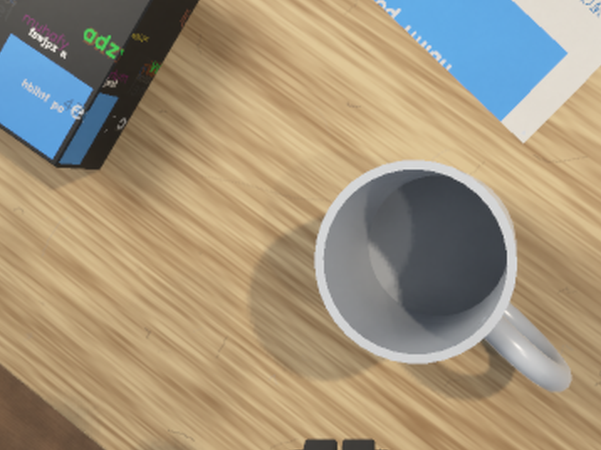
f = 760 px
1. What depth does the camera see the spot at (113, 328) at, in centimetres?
That's 36.6 cm.
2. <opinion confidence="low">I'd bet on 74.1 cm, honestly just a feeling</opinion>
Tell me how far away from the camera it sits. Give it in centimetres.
The spot at (113, 328) sits about 36.6 cm away.
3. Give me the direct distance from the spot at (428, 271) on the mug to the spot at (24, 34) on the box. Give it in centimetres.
Approximately 19.8 cm.
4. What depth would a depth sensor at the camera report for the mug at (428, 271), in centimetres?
It's 31.9 cm away.
